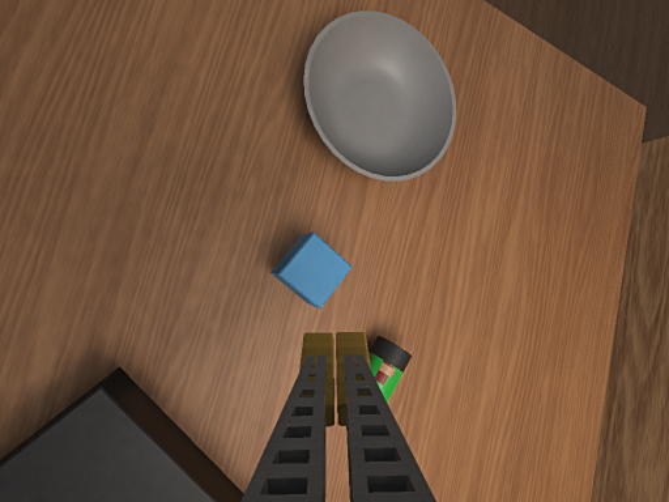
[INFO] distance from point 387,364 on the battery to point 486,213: 151 millimeters
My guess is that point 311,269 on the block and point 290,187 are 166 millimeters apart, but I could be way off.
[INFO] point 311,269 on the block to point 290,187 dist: 62 millimeters
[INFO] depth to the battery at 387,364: 211 millimeters
